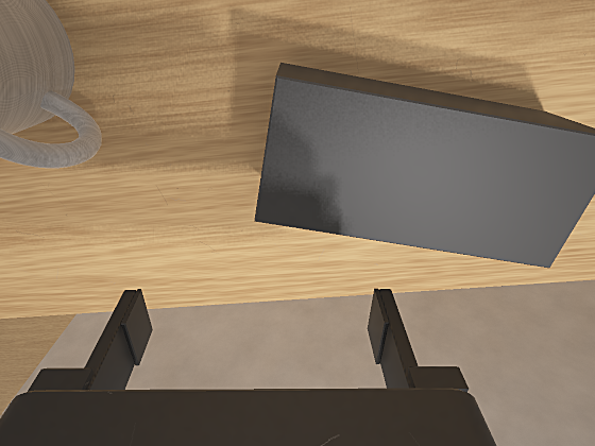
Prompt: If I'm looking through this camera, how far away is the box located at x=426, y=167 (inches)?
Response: 6.2

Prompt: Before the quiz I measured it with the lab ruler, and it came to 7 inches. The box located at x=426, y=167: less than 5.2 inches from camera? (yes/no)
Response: no

